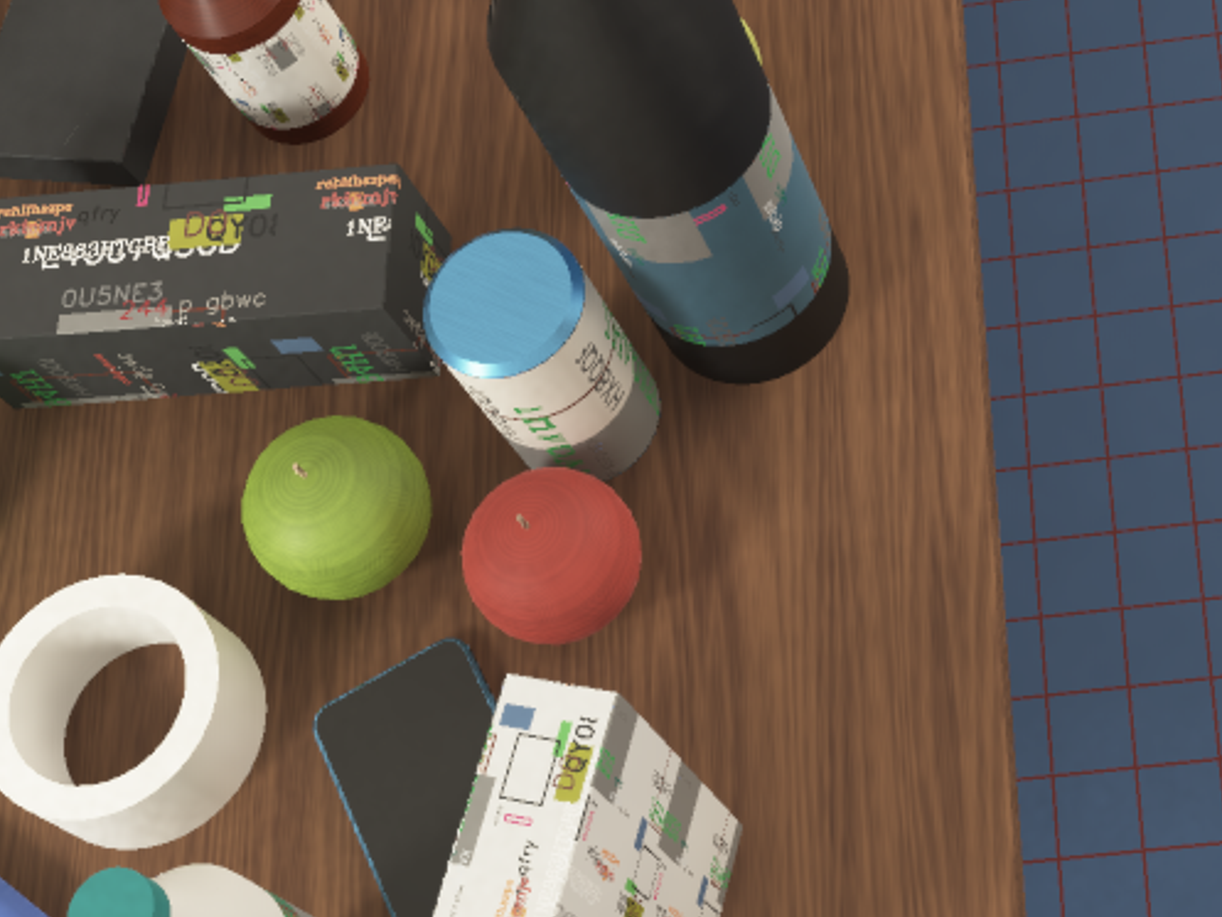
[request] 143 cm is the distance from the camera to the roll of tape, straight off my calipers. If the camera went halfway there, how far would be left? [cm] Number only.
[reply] 71.5
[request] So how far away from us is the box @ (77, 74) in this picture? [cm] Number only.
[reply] 160.4
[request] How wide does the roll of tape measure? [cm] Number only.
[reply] 15.4
